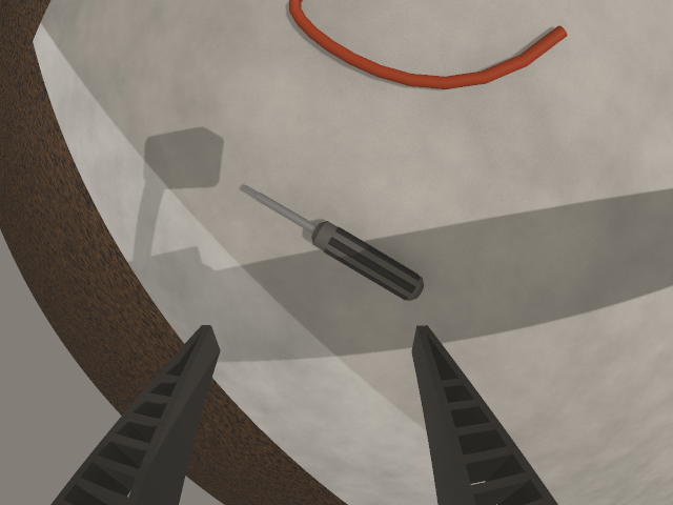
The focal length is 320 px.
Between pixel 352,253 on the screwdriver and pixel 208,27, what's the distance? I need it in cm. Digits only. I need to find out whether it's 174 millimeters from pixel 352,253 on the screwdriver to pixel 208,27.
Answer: 15.9
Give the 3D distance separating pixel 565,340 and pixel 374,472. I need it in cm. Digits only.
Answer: 24.9
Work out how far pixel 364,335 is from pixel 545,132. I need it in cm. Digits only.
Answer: 16.3
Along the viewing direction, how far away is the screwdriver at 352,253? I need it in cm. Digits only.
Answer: 16.4
